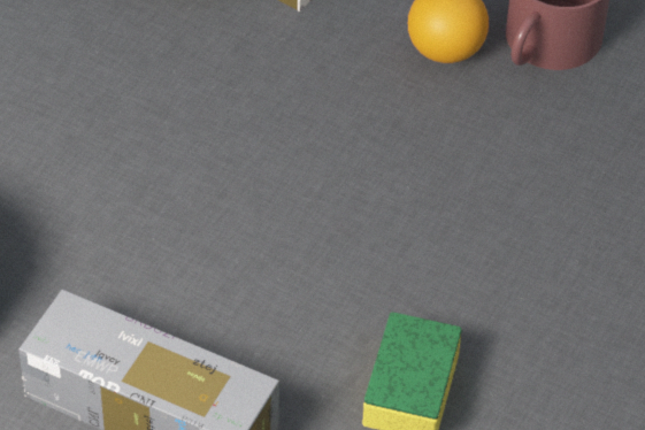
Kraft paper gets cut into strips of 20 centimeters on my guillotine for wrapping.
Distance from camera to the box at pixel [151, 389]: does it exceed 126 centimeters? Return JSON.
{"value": true}
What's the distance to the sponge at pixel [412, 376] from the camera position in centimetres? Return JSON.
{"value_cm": 188}
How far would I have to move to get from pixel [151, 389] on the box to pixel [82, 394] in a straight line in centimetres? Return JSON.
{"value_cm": 7}
